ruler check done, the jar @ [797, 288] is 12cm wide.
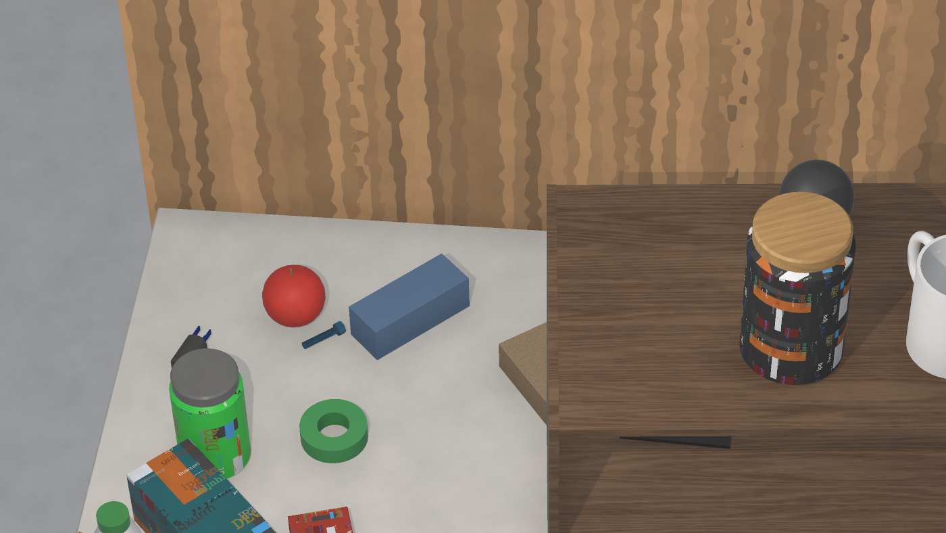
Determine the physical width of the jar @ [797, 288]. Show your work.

Real size = 12.0 cm (from the question)
There's nothing to calculate: the width is 12.0 cm.
